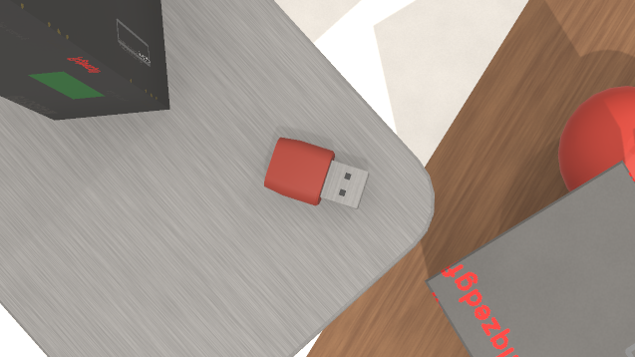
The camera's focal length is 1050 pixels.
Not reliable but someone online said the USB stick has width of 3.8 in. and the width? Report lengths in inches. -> Looks like 0.7 in.
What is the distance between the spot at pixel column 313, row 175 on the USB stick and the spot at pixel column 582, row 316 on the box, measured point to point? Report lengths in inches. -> It comes to 3.8 in.
